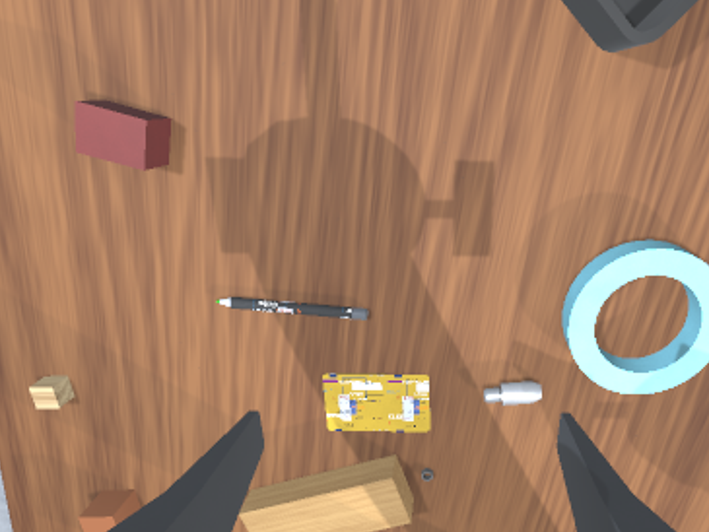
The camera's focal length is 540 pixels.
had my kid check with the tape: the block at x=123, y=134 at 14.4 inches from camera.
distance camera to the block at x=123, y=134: 14.4 inches
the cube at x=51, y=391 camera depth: 17.7 inches
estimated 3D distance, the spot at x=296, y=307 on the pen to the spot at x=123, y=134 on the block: 5.9 inches
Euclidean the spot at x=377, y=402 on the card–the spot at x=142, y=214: 8.5 inches
